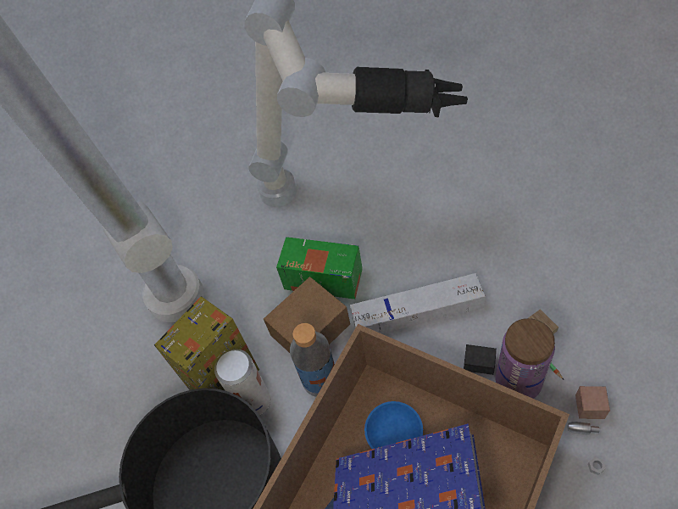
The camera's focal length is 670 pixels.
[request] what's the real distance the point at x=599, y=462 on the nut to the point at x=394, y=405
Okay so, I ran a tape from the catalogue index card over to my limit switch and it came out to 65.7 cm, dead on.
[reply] approximately 28.8 cm
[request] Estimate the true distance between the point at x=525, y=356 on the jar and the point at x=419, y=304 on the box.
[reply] approximately 21.8 cm
